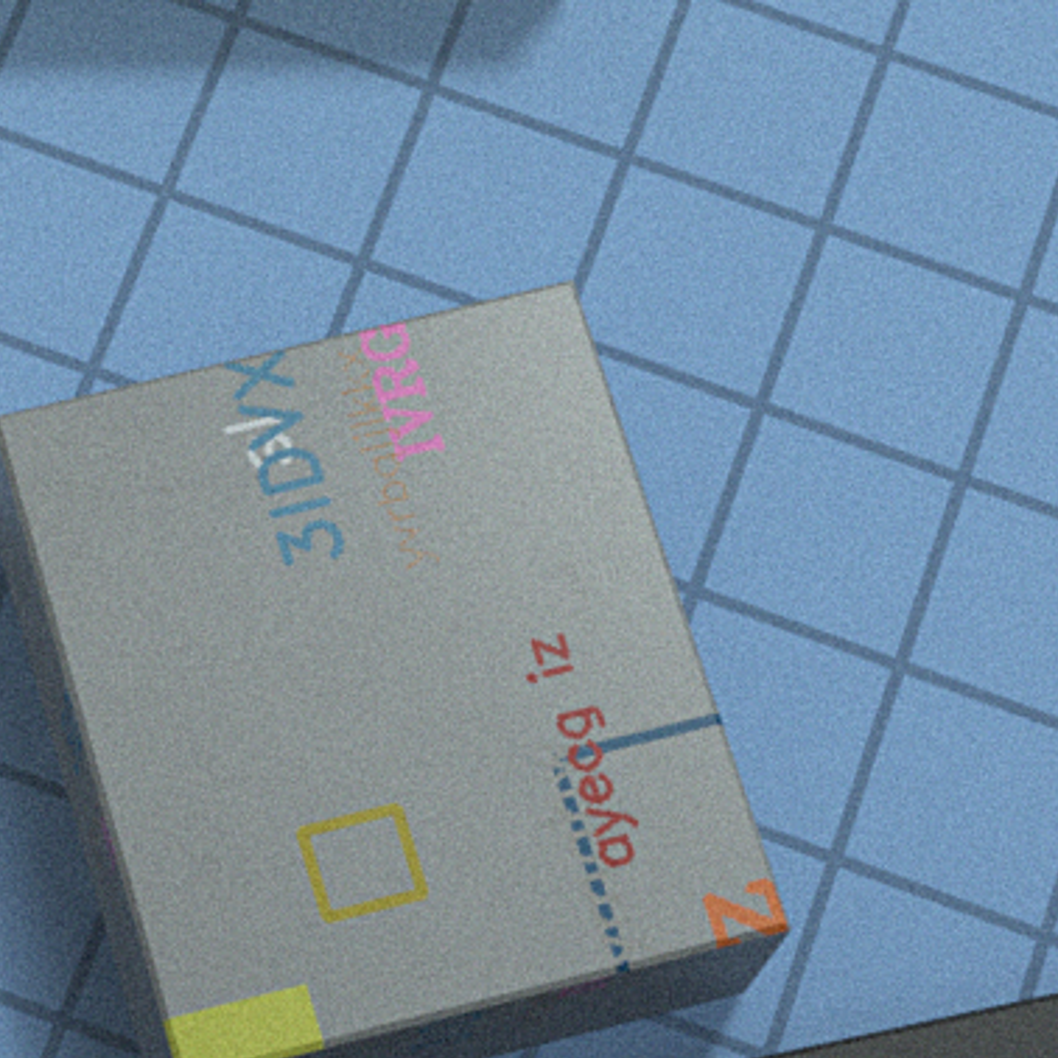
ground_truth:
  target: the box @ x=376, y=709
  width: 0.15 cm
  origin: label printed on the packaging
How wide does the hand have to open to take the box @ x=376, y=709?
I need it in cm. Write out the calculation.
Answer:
0.15 cm can't be right, so I'll go by the picture.
Distance: about 50.2 cm
Edges: (69, 789), (683, 616)
Apparent span = sqrt((683 - 69)^2 + (789 - 616)^2) = 638 px
Focal length: about 4230 px
Physical span = distance * apparent span / focal length = 50.2 * 638 / 4230 = 7.6 cm
